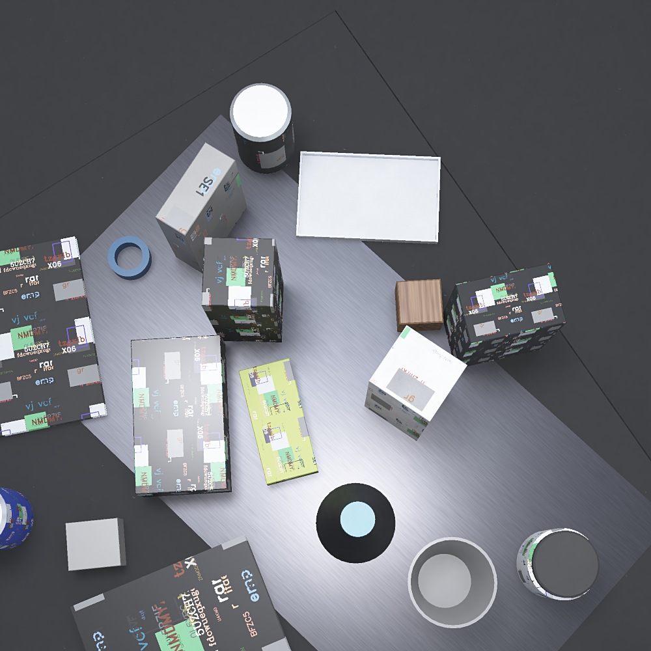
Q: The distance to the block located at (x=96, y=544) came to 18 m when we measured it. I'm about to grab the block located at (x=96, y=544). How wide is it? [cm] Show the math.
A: 18 m can't be right, so I'll go by the picture.
Depth ≈ 134.9 cm
Edges: (67, 547), (124, 541)
Apparent size = √((124 − 67)² + (547 − 541)²) = 57 px
Focal length ≈ 1260 px
True size = depth × apparent size ÷ focal length = 134.9 × 57 ÷ 1260 = 6.1 cm
